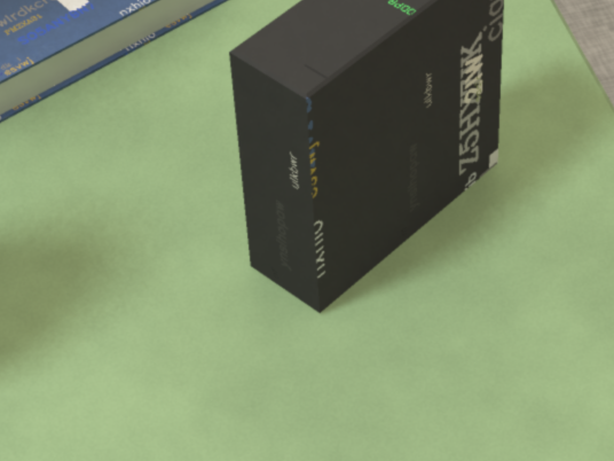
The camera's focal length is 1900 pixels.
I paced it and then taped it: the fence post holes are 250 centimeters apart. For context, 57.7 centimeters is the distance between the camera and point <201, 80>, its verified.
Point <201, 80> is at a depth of 57.7 centimeters.
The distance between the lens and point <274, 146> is 47.7 centimeters.
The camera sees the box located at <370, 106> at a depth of 47.7 centimeters.
